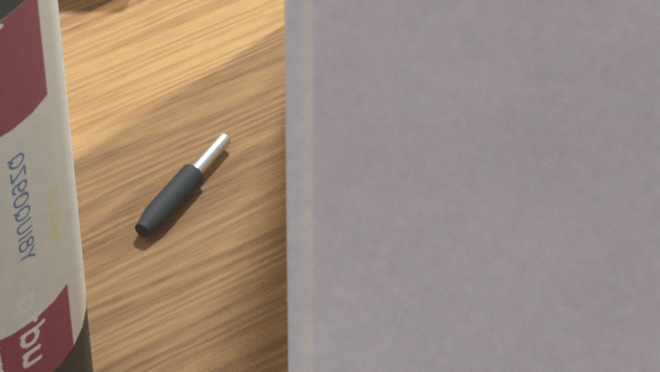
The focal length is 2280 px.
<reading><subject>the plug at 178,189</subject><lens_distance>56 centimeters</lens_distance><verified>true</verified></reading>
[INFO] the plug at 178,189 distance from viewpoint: 56 centimeters
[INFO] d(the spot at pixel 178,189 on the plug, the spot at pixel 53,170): 11 centimeters
